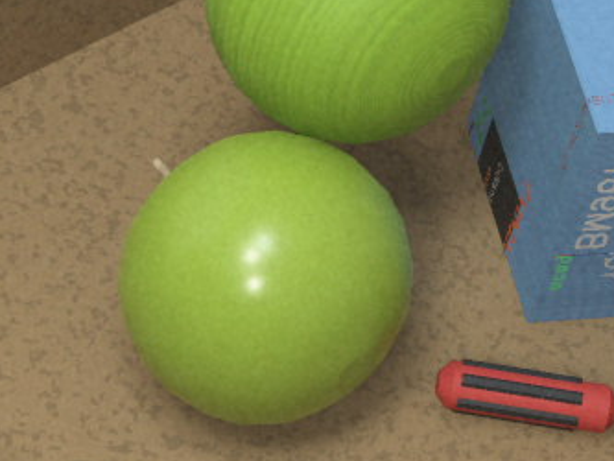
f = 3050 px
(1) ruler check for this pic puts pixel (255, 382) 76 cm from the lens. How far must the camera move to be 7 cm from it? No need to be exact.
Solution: 69 cm
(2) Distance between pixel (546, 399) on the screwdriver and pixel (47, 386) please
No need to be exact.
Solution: 13 cm
